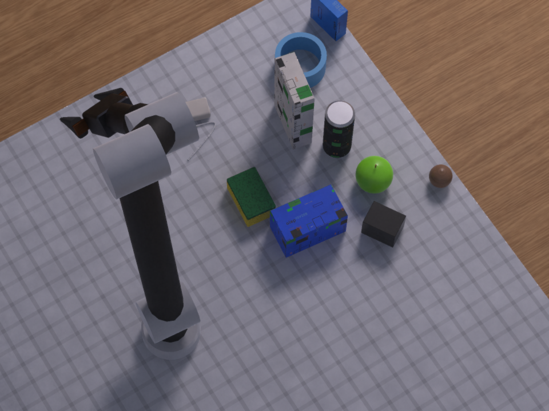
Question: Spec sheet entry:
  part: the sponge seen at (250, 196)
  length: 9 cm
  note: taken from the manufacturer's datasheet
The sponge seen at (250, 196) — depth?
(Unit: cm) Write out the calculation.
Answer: True size = 9.0 cm (your figure)
Opposite edges: (239, 173), (263, 219)
Size in pixels = sqrt((263 - 239)**2 + (219 - 173)**2) = 52 px
Focal length ~ 1540 px
Distance from the camera = focal length * true size / size in pixels = 1540 * 9.0 / 52 = 266.5 cm
